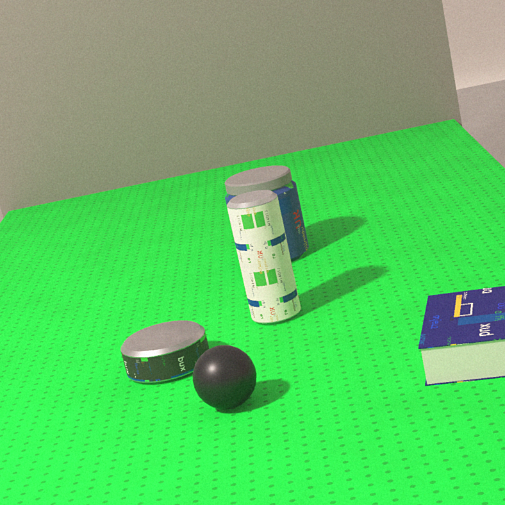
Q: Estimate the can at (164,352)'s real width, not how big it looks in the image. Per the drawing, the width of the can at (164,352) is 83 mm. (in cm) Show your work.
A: Physical size = 8.3 cm (given)
So the width is 8.3 cm.
